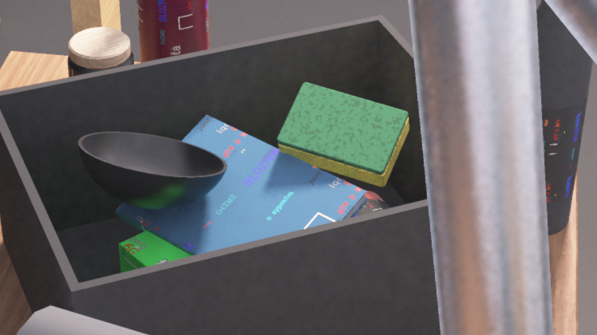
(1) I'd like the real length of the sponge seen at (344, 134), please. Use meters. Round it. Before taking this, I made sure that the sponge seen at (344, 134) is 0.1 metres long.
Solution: 0.1 metres
